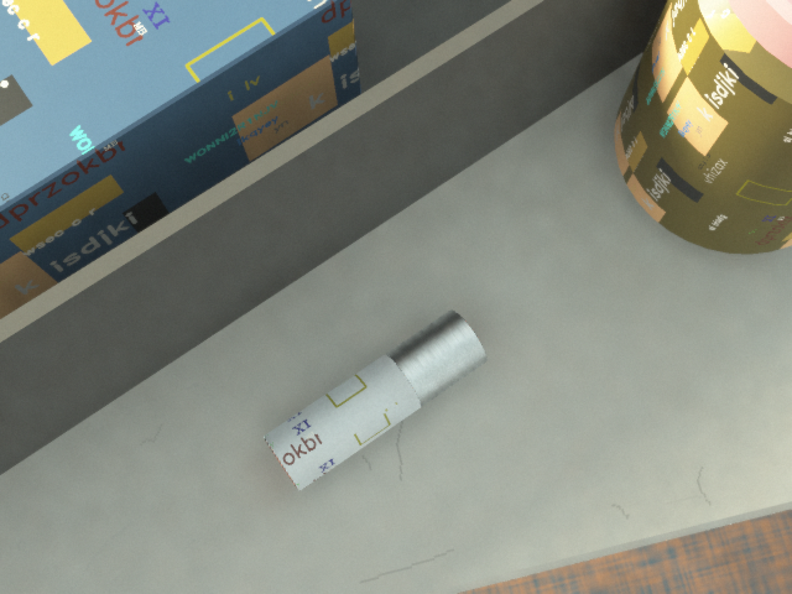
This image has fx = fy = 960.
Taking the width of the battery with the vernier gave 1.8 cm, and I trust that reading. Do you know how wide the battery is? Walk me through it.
Actual span = 1.8 cm, as given
No estimate is needed, so the answer is 1.8 cm.
